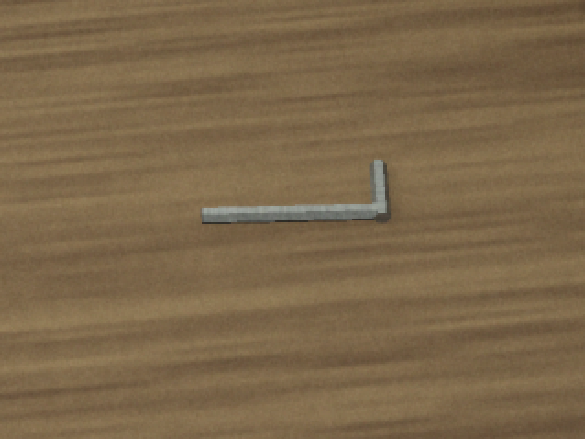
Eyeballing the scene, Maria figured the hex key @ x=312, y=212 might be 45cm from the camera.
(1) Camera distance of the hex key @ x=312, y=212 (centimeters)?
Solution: 51cm
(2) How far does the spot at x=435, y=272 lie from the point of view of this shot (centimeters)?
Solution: 51cm
